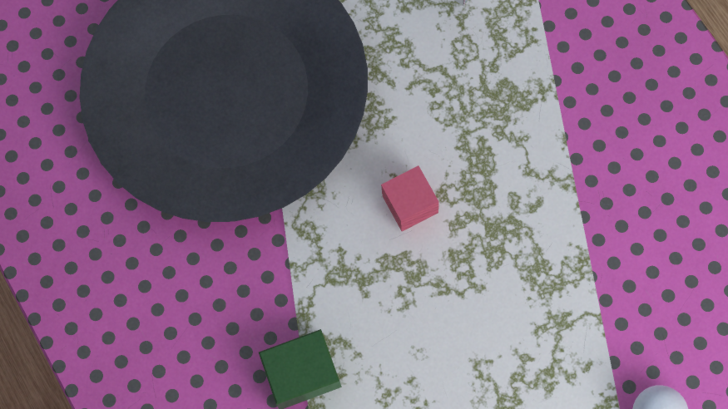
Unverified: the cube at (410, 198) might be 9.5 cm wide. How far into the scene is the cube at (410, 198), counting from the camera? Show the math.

Real size ≈ 3.5 cm
Edge pixels: (389, 209), (430, 187)
Apparent size = sqrt((430 - 389)^2 + (209 - 187)^2) = 47 px
Focal length ≈ 1530 px
Depth = focal length * real size / apparent size = 1530 * 3.5 / 47 = 113.9 cm
